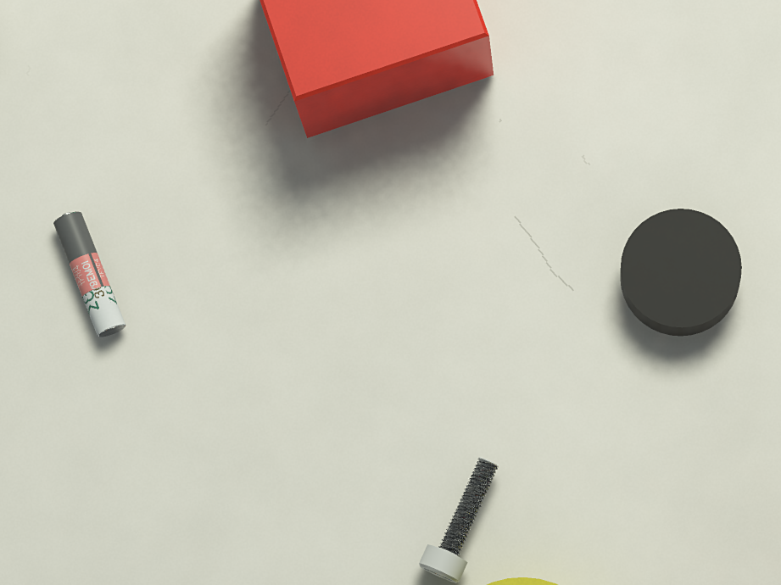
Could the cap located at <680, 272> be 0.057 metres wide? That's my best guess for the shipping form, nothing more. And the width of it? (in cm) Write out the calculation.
Depth ≈ 120.3 cm
Edges: (621, 268), (740, 275)
Size in pixels = √((740 − 621)² + (275 − 268)²) = 119 px
Focal length ≈ 3480 px
Physical size = depth × size in pixels ÷ focal length = 120.3 × 119 ÷ 3480 = 4.1 cm
